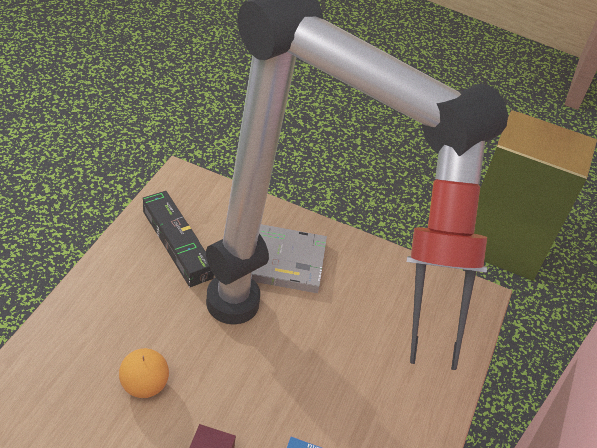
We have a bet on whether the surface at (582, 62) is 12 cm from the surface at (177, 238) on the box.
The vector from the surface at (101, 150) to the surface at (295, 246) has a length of 134 cm.
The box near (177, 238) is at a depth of 136 cm.
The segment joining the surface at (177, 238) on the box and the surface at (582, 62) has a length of 209 cm.
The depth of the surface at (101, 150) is 255 cm.
